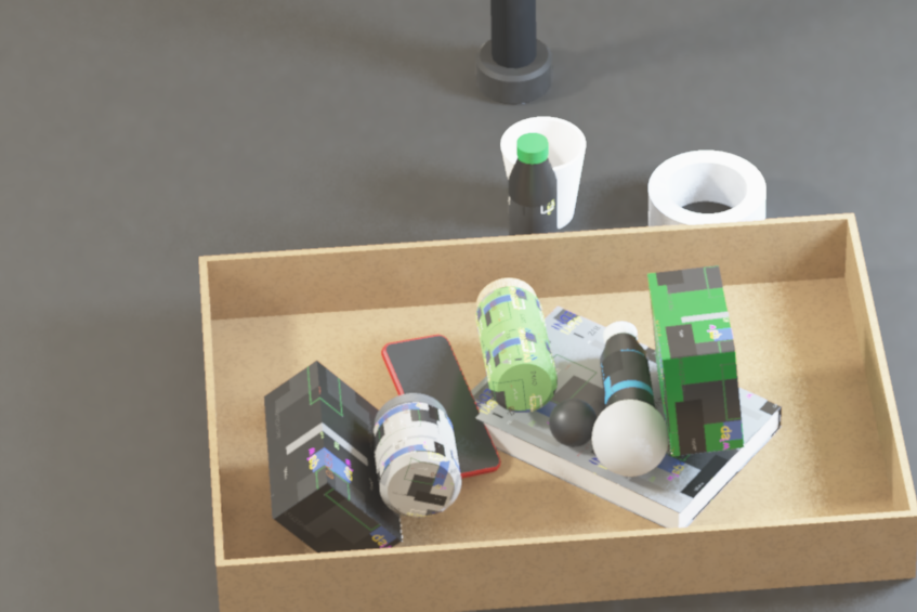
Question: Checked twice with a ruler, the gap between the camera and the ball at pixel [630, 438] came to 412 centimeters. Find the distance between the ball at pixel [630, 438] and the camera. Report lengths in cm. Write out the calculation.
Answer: Depth = 412.0 cm, as given
Answer: 412.0 cm
